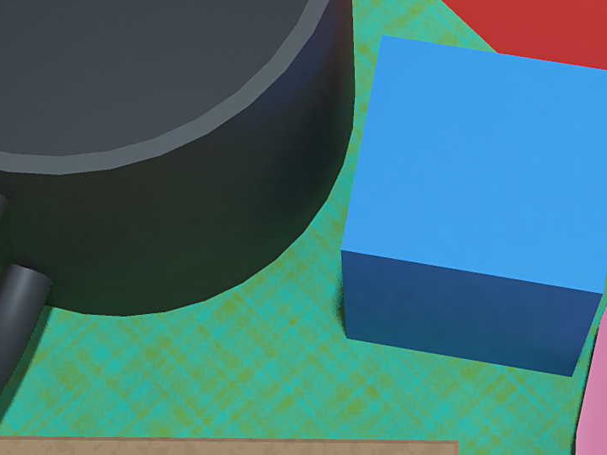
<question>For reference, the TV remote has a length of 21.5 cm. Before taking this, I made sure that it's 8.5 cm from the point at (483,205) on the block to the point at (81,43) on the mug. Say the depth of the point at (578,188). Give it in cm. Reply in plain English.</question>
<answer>In camera coordinates, the point at (578,188) has a depth of 25.4 cm.</answer>
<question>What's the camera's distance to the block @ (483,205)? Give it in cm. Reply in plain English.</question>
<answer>The block @ (483,205) has a depth from the camera of 25.3 cm.</answer>
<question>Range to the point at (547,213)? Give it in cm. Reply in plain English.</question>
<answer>The point at (547,213) is at a depth of 25.3 cm.</answer>
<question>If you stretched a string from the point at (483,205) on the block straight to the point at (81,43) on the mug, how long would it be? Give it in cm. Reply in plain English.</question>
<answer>Between the point at (483,205) on the block and the point at (81,43) on the mug, the distance is 8.5 cm.</answer>
